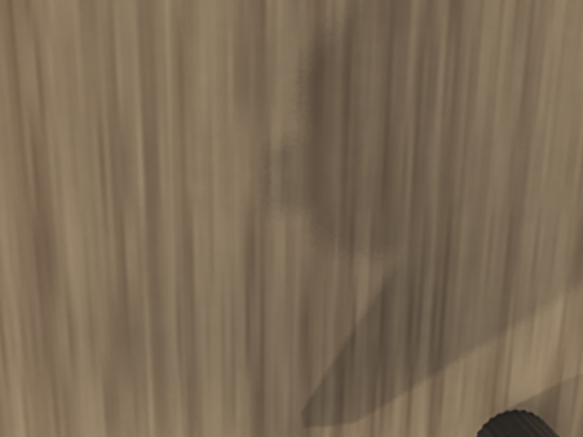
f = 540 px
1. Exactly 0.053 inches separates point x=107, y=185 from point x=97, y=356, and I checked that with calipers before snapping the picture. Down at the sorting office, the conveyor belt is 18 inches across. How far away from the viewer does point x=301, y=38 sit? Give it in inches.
4.9 inches
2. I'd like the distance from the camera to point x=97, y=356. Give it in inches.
5.2 inches
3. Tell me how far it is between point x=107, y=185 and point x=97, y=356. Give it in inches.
I think there's been a mix-up: it looks like 1.7 inches, not 0.053 inches.
